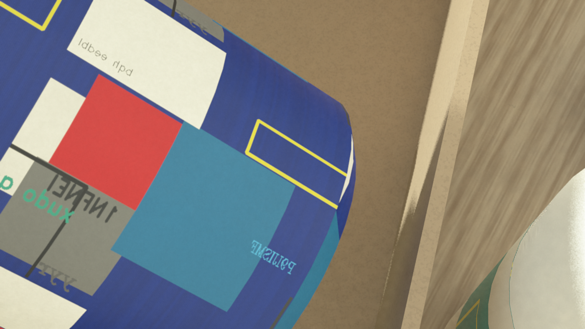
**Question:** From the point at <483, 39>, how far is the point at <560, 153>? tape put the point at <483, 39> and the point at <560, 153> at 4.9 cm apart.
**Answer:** 4.9 cm.

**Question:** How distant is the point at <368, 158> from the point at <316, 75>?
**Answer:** 3.5 cm.

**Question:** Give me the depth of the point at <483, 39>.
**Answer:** 33 cm.

